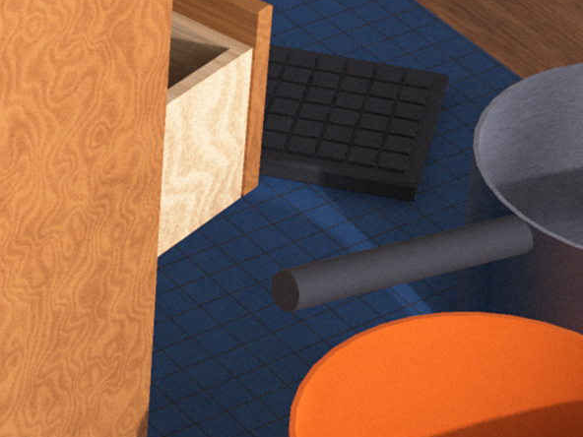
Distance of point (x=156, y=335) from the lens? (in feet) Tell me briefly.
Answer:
Somewhere near 5.4 ft.
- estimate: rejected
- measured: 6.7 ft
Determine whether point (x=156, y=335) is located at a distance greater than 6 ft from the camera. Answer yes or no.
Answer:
yes
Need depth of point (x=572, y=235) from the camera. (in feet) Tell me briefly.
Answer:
7.1 ft.
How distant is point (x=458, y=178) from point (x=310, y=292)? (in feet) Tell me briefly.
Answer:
1.4 ft
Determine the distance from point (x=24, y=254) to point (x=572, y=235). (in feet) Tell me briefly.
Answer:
2.1 ft
